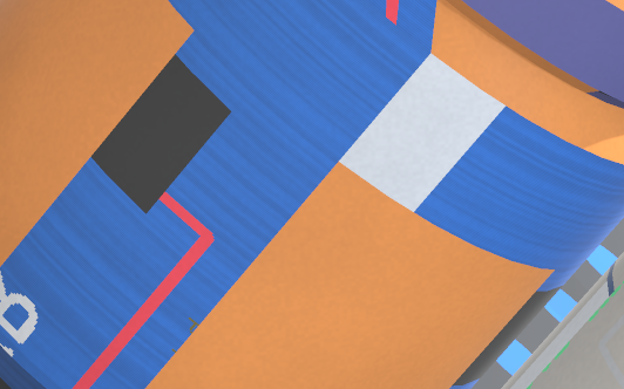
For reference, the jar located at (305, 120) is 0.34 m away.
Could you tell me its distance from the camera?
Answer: 0.34 m.
